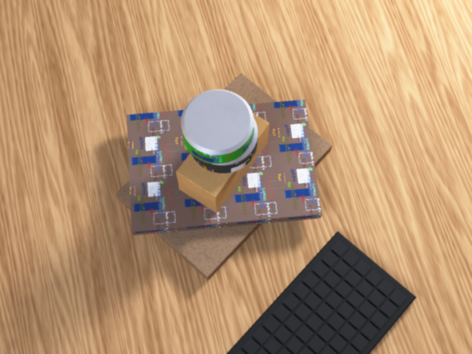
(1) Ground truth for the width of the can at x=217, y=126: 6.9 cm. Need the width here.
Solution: That's given as 6.9 cm.
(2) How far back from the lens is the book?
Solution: That's 79.2 cm.
